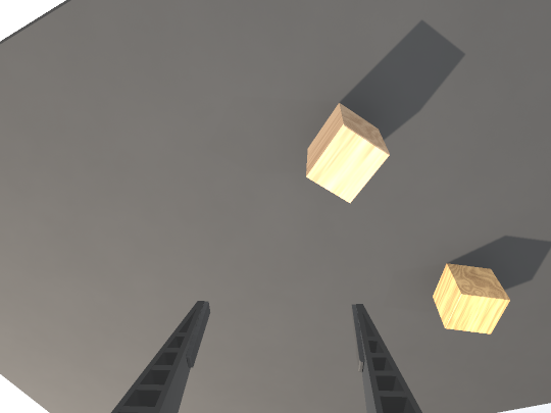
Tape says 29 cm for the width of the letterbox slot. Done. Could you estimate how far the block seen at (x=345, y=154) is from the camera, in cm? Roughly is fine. 23
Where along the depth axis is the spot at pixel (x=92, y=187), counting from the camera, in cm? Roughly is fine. 32
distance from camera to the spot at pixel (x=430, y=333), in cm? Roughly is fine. 37
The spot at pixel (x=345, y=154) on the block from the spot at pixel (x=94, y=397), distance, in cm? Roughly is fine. 46
